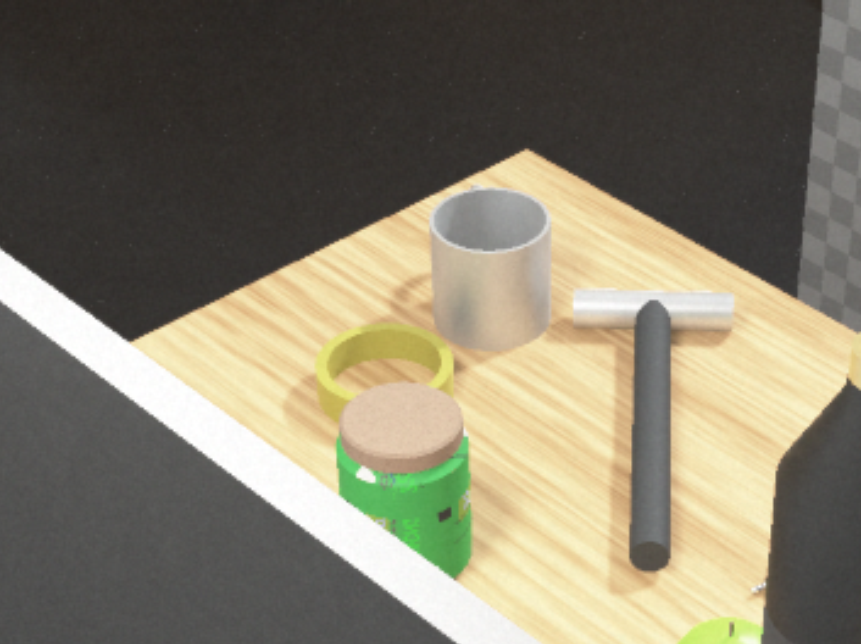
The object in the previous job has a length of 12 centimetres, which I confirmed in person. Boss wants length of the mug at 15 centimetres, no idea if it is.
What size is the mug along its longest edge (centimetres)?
11.4 centimetres
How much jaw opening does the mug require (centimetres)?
7.9 centimetres
